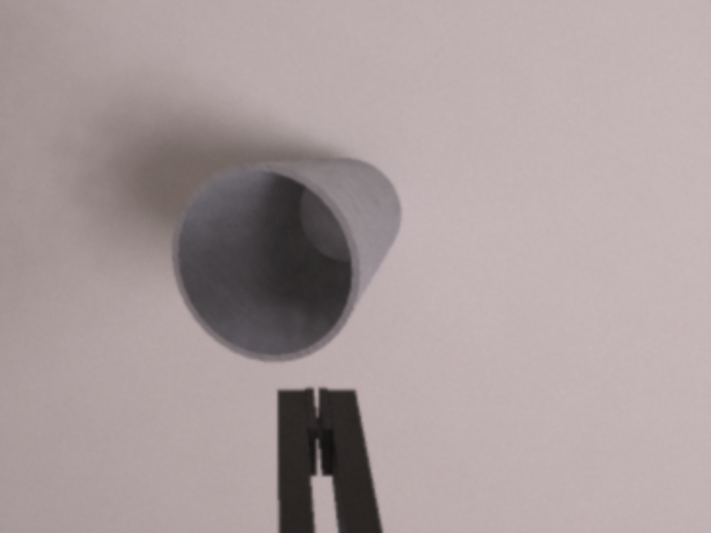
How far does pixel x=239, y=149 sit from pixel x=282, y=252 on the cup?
roughly 6.9 centimetres

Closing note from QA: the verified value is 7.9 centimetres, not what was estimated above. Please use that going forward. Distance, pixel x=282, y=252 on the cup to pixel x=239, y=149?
7.9 centimetres

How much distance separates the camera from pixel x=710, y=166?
roughly 42.4 centimetres

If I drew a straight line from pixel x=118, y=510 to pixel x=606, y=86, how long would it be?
roughly 44.1 centimetres

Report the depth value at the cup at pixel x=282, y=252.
roughly 46.4 centimetres

